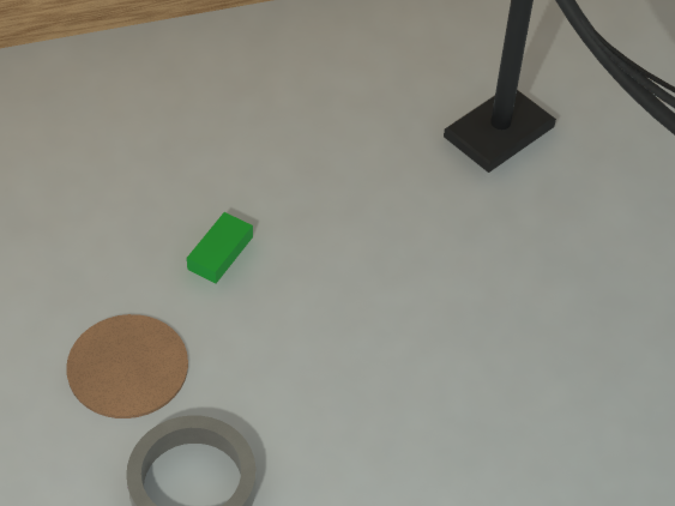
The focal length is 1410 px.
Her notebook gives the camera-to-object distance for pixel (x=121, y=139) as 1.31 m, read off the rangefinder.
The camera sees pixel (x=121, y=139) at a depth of 1.31 m.
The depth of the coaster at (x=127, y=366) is 1.152 m.
